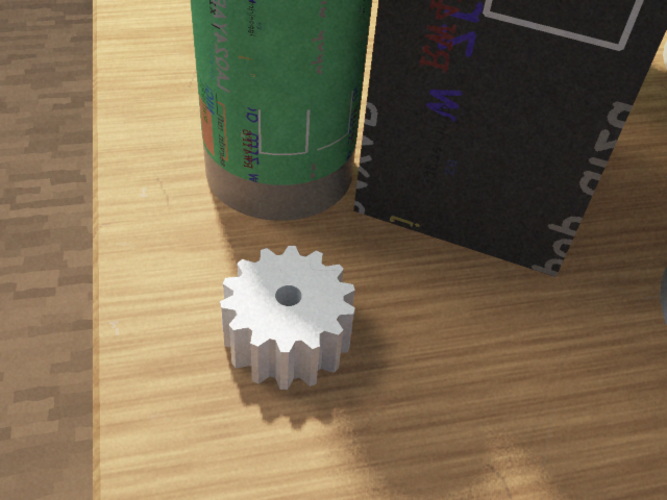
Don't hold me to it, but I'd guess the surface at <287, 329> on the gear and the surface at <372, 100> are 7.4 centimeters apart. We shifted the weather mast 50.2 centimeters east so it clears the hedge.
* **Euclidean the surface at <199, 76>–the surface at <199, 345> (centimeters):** 7.4
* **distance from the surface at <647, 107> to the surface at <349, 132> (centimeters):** 13.1
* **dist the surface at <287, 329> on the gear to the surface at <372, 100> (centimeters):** 6.6
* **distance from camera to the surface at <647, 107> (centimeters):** 27.9
